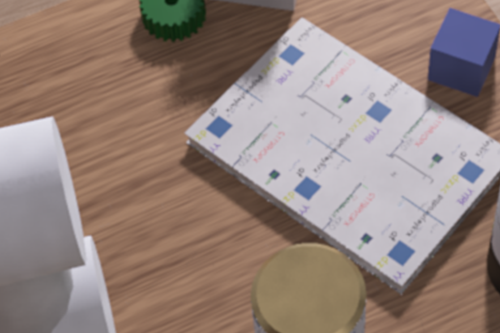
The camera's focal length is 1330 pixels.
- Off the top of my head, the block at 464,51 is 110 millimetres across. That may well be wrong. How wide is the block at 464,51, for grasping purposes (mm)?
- 48 millimetres
